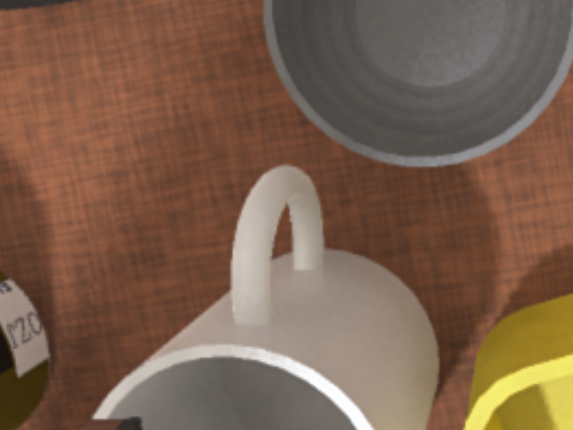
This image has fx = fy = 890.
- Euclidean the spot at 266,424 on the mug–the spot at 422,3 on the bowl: 16 cm
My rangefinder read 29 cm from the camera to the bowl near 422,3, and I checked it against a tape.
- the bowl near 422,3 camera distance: 29 cm
